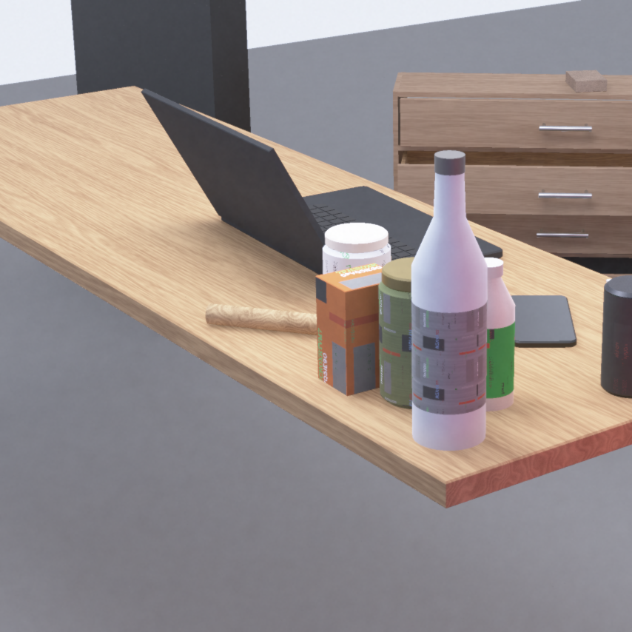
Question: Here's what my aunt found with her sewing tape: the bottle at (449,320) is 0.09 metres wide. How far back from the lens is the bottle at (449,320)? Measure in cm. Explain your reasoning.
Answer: Physical span ~ 9.0 cm (your figure)
Edges: (411, 300), (486, 300)
Span in the image = 486 - 411 = 75 px
Focal length ~ 1770 px
Depth = focal length * physical span / span in the image = 1770 * 9.0 / 75 = 212.4 cm
